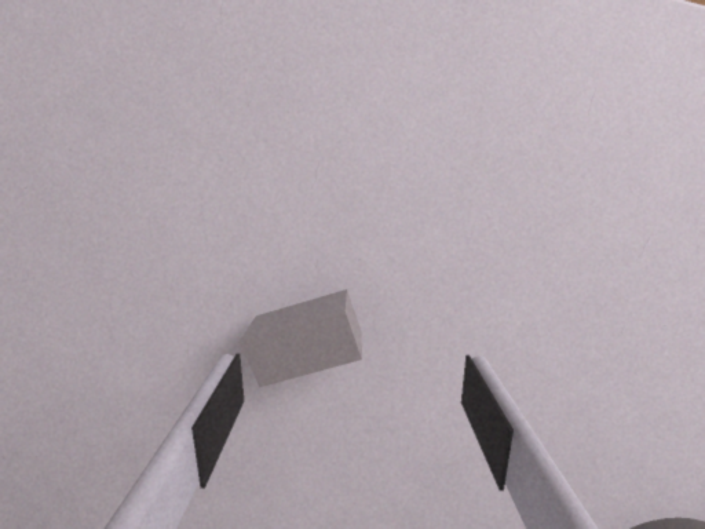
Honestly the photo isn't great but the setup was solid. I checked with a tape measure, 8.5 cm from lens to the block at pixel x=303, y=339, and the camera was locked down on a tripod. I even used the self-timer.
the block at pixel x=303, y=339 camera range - 8.5 cm
